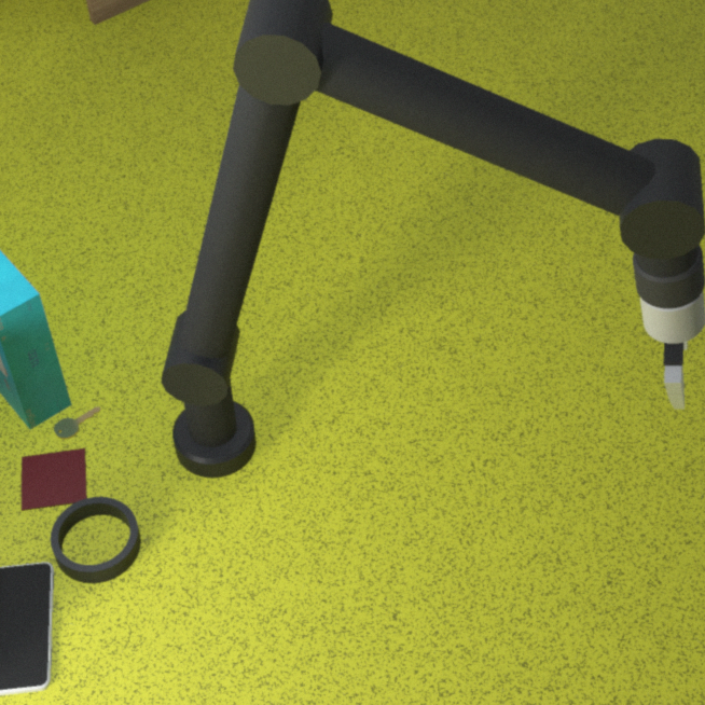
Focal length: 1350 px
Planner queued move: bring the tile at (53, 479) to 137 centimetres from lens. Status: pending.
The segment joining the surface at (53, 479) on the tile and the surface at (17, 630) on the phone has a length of 19 centimetres.
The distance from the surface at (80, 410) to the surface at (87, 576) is 23 centimetres.
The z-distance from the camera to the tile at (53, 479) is 149 centimetres.
